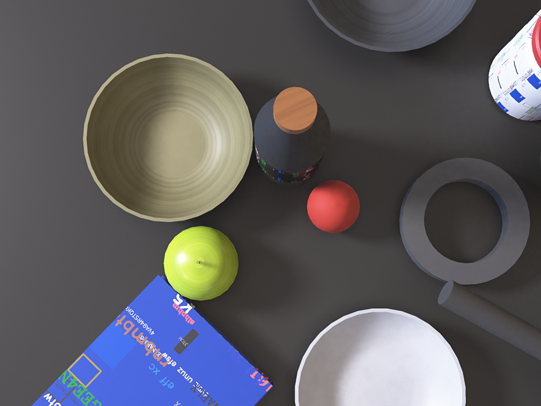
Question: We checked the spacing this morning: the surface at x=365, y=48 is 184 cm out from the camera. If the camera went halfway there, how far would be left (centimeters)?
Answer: 92 cm

